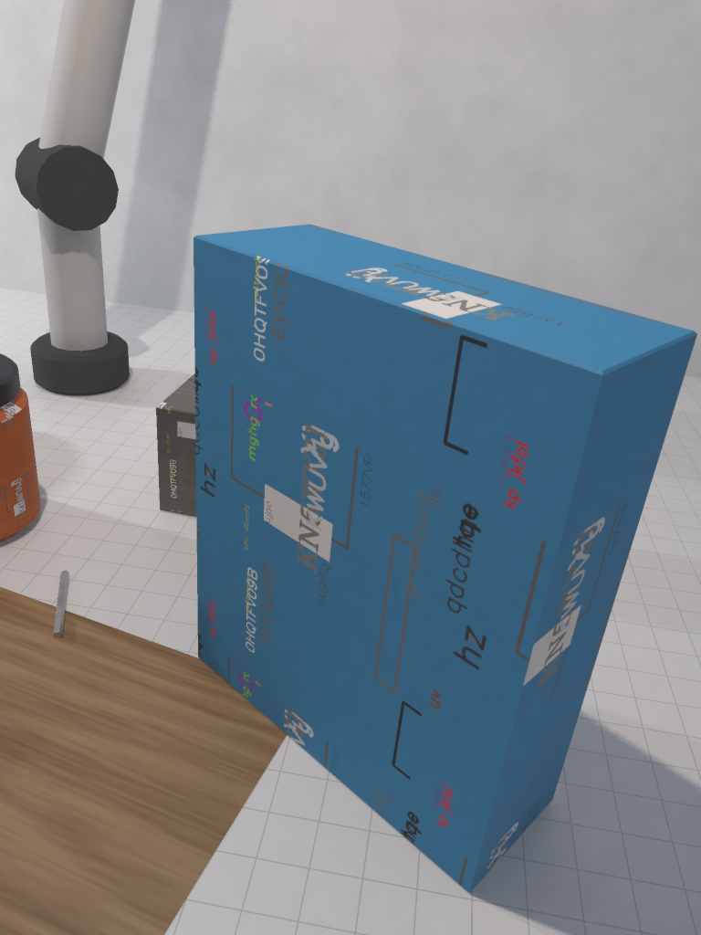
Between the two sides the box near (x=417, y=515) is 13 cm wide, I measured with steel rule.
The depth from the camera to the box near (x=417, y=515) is 18 cm.
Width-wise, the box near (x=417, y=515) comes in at 13 cm.
